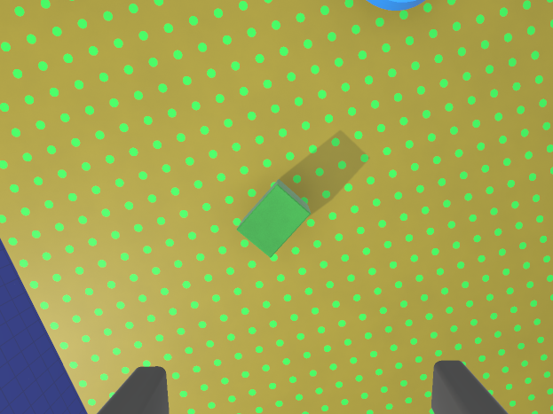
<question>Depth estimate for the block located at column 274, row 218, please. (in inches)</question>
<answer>I'd estimate 10.7 inches.</answer>
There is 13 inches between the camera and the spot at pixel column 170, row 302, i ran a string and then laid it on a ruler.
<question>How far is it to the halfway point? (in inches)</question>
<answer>That would be 6.5 inches.</answer>
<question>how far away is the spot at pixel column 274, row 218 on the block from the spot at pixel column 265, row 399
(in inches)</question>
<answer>8 inches</answer>
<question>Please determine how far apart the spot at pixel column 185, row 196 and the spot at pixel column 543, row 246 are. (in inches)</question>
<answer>It comes to 13.7 inches.</answer>
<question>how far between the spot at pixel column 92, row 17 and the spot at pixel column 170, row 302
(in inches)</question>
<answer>I get 9.9 inches.</answer>
